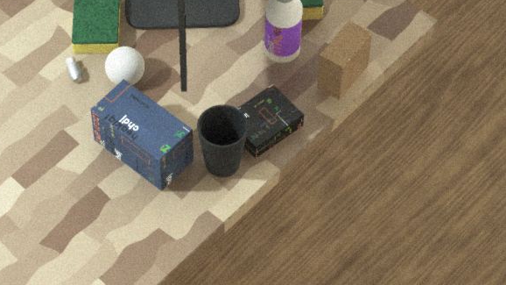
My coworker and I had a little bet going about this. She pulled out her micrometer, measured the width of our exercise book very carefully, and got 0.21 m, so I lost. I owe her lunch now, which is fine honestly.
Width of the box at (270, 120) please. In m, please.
That'd be about 0.08 m.

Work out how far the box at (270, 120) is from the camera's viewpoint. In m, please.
The box at (270, 120) sits about 2.24 m away.

